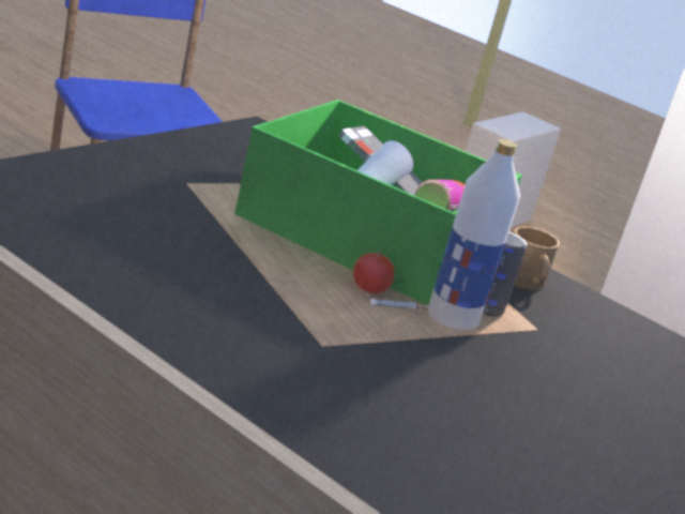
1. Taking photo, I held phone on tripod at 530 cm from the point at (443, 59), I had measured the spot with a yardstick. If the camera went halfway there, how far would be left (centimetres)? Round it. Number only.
265
